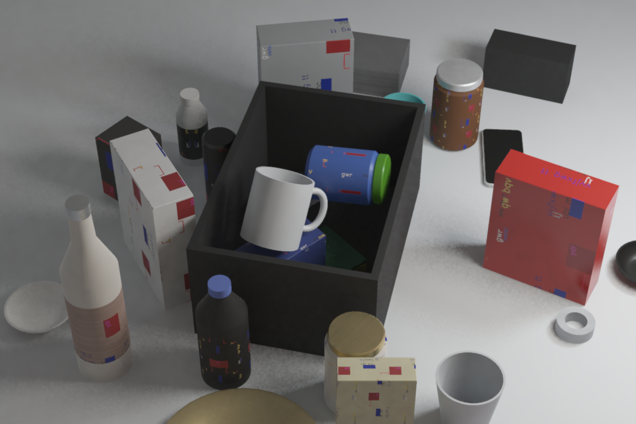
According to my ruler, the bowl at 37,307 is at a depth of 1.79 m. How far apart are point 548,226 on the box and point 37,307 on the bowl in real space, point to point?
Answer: Roughly 0.74 m.
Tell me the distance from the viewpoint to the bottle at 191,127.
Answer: Roughly 1.97 m.
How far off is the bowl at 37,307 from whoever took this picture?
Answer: 1.79 m.
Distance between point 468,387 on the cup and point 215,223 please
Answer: Roughly 0.42 m.
